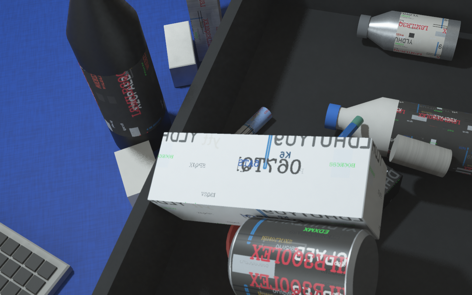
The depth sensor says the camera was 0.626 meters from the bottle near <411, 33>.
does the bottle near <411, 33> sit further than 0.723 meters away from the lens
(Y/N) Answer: N
